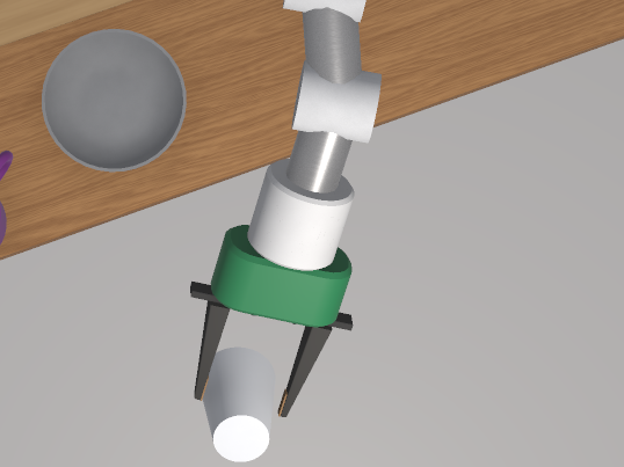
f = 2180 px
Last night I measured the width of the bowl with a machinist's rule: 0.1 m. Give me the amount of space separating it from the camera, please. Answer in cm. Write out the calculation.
Real size ≈ 10.0 cm (given)
Edges: (42, 100), (186, 100)
Apparent size = 186 - 42 = 144 px
Distance = focal length × real size / apparent size = 2180 × 10.0 / 144 = 151.4 cm
